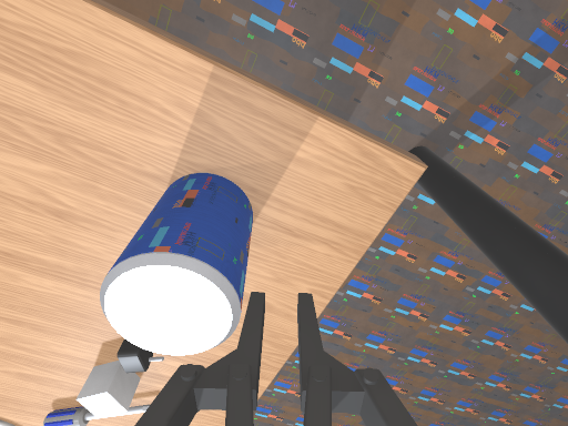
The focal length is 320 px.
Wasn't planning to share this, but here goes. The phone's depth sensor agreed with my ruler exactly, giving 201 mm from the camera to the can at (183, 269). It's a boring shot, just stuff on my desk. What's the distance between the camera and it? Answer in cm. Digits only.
20.1
